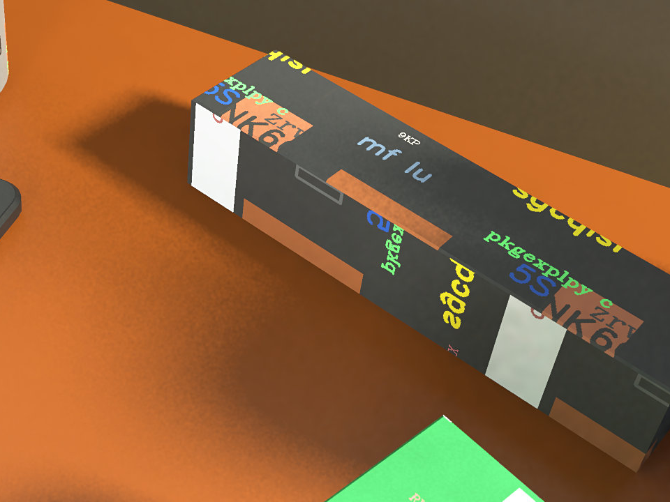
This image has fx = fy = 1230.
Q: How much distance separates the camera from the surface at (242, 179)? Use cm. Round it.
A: 44
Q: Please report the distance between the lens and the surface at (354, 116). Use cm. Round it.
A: 44
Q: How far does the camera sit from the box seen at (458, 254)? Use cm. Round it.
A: 40
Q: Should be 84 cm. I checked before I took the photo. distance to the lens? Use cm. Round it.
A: 84
